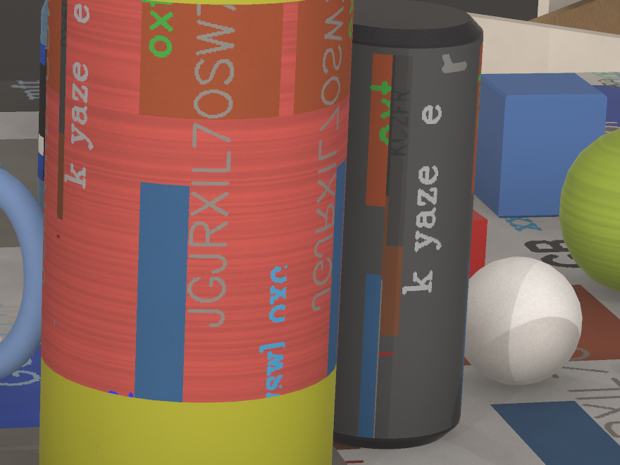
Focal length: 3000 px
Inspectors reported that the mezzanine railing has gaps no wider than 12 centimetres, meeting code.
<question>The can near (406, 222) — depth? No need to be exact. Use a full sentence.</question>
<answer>The camera sees the can near (406, 222) at a depth of 91 centimetres.</answer>
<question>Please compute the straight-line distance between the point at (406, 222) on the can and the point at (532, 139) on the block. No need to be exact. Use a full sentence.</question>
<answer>Measured point to point, the point at (406, 222) on the can and the point at (532, 139) on the block are 29 centimetres apart.</answer>
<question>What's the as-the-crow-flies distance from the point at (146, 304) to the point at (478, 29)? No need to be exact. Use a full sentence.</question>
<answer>The straight-line distance between the point at (146, 304) and the point at (478, 29) is 15 centimetres.</answer>
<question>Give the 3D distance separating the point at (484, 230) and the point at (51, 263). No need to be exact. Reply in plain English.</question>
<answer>Straight-line distance, the point at (484, 230) to the point at (51, 263): 26 centimetres.</answer>
